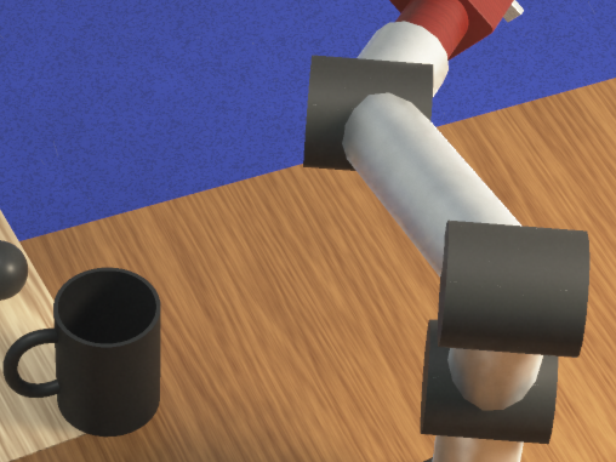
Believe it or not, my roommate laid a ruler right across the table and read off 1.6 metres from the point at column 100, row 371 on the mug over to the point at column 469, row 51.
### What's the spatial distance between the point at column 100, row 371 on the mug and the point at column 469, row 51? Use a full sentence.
The straight-line distance between the point at column 100, row 371 on the mug and the point at column 469, row 51 is 1.6 metres.

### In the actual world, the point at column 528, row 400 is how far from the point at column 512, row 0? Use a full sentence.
Measured in 3D, the distance from the point at column 528, row 400 to the point at column 512, row 0 is 0.3 metres.

